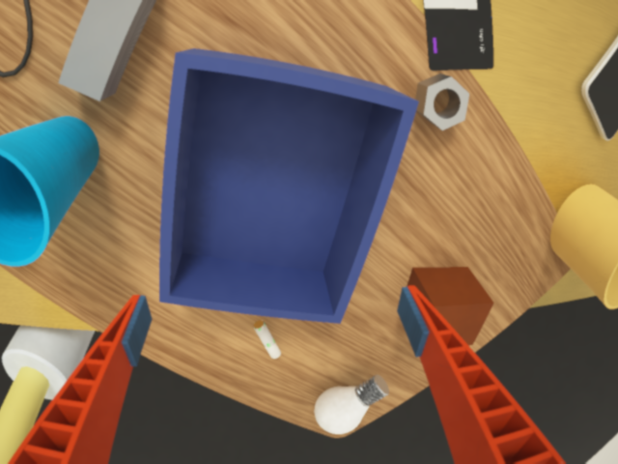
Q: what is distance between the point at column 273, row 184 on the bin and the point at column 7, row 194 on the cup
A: 7.1 inches.
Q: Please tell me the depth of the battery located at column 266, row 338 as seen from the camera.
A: 12.5 inches.
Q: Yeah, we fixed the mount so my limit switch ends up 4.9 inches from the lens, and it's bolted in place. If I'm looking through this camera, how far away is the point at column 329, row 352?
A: 13.9 inches.
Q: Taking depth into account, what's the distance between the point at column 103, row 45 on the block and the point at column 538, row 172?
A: 13.3 inches.
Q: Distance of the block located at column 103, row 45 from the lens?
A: 6.6 inches.
